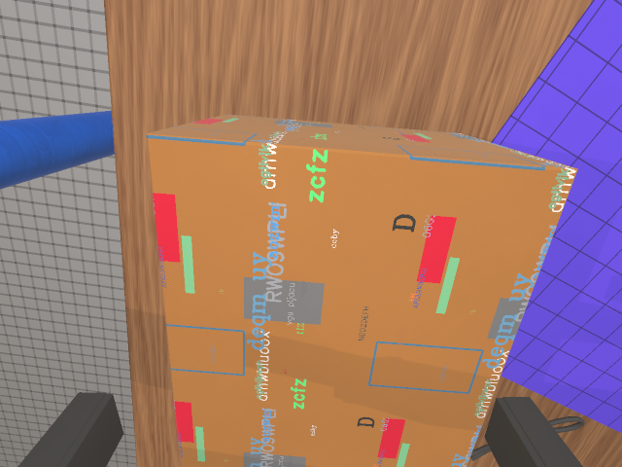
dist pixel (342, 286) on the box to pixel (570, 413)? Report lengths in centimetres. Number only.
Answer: 28.1
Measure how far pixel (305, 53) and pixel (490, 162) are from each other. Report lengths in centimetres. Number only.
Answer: 12.3
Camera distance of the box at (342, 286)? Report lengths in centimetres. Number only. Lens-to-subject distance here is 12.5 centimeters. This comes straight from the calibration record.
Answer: 12.5
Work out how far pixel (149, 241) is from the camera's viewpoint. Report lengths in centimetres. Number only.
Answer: 23.1
